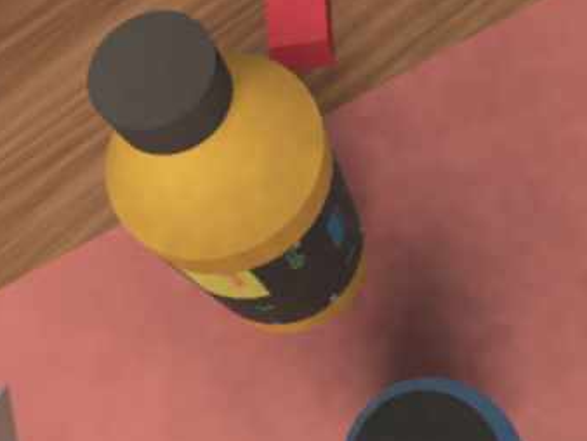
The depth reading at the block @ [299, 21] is 301 mm.
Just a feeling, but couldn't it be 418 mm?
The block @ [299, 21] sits 301 mm from the camera.
